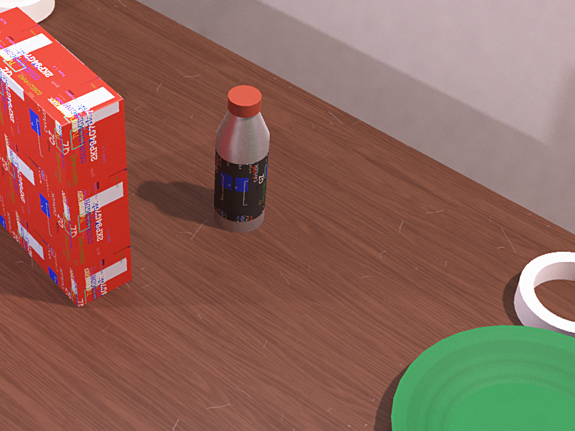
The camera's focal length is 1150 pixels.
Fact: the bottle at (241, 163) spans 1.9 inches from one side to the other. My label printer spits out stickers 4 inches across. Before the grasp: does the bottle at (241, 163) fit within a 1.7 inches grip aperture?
No
